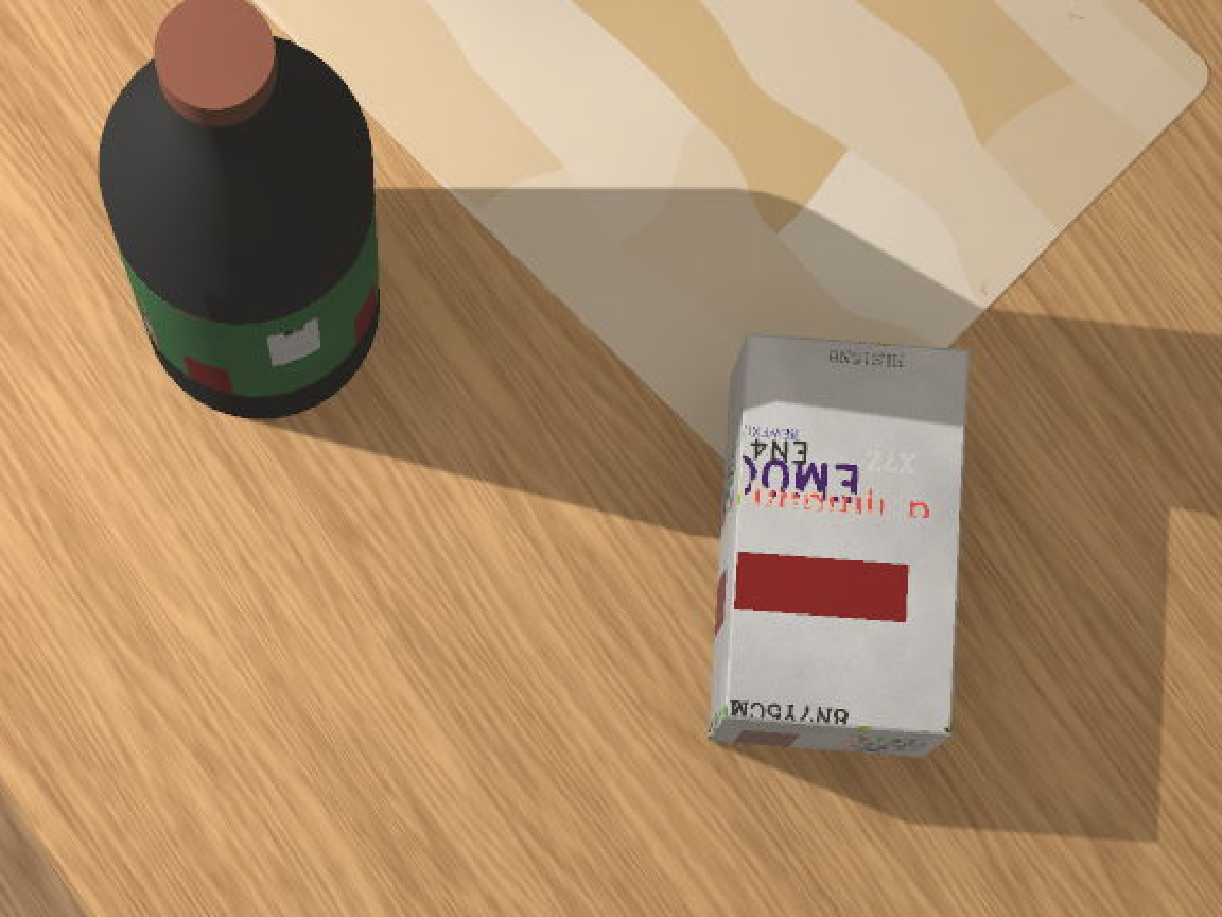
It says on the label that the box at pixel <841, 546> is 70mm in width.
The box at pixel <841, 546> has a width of 70mm.
